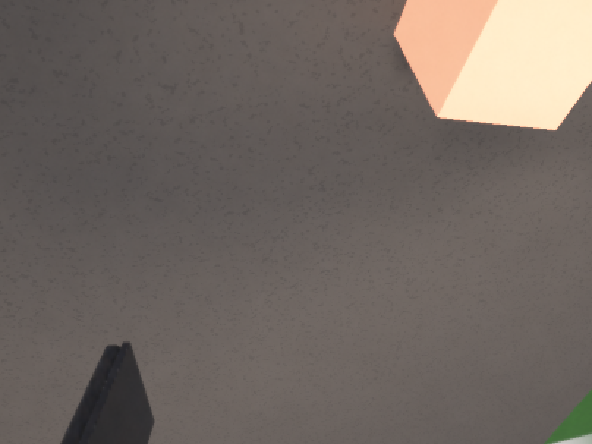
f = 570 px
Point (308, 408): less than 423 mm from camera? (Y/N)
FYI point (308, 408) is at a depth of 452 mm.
N
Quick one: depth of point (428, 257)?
approx. 319 mm
